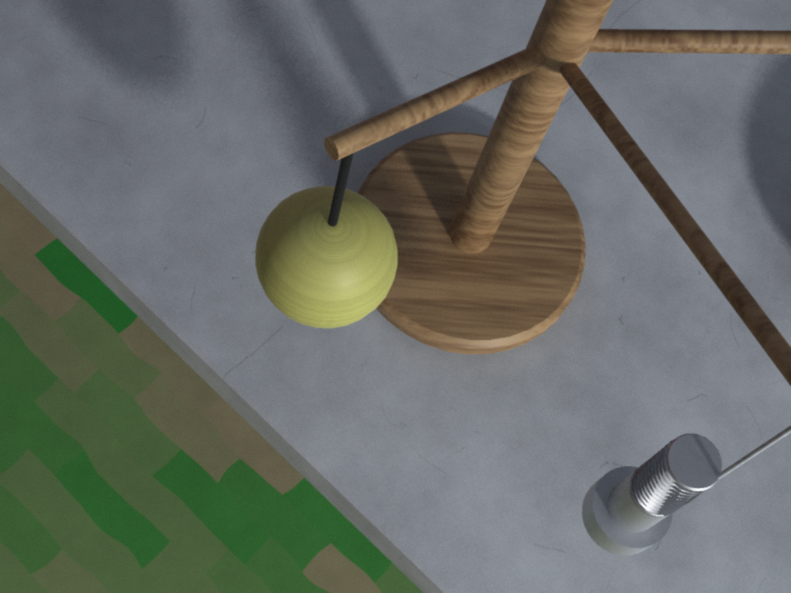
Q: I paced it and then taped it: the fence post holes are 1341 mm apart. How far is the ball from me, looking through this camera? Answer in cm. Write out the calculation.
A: Physical size ≈ 5.5 cm
Endpoints: (255, 257), (396, 257)
Size in pixels = 396 - 255 = 141 px
Focal length ≈ 1230 px
Depth = focal length * physical size / size in pixels = 1230 * 5.5 / 141 = 48.0 cm
